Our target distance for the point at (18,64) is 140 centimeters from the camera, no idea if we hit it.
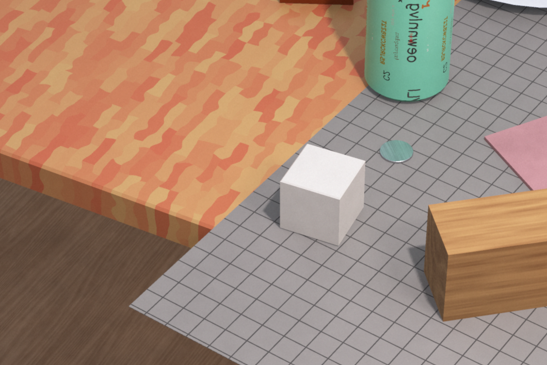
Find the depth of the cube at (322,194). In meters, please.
Close to 1.224 meters.
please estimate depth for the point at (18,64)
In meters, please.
1.409 meters, roughly.
